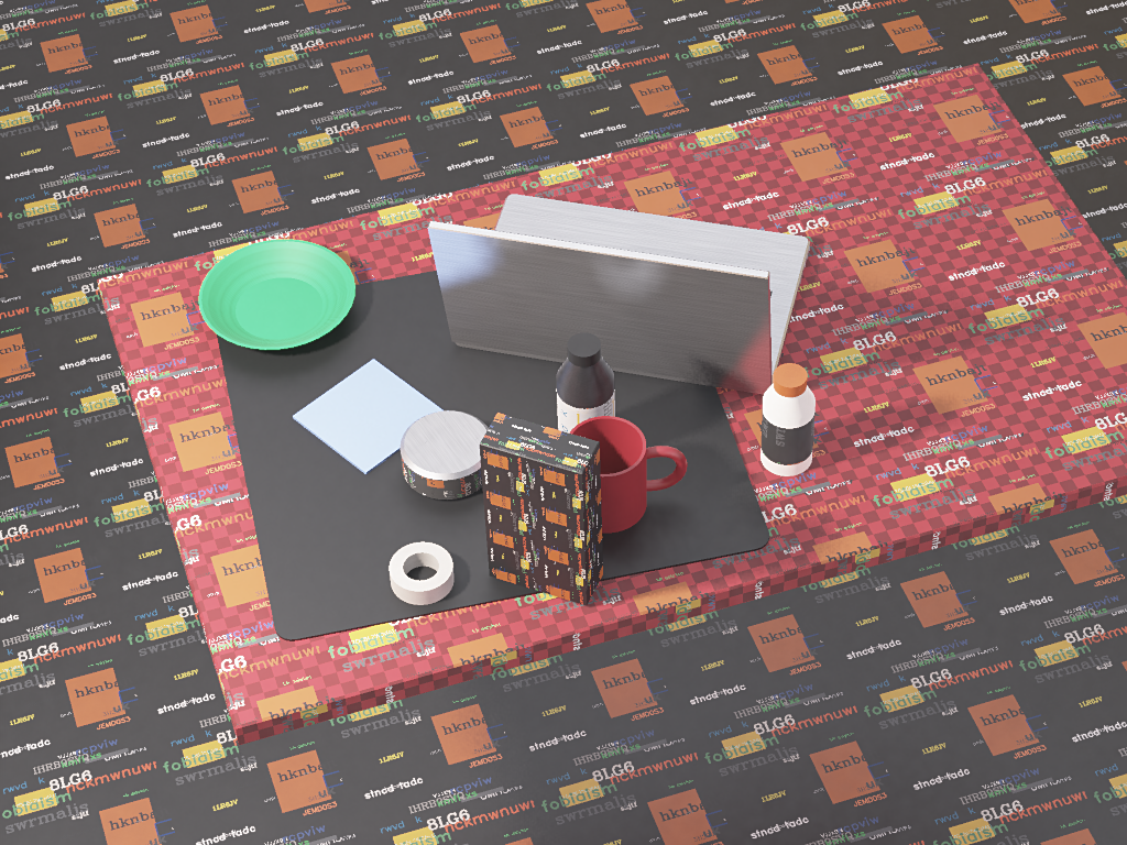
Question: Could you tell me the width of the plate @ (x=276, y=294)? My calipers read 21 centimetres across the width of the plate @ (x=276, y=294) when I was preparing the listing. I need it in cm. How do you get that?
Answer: Real span = 21.0 cm (from the question)
Answer: 21.0 cm
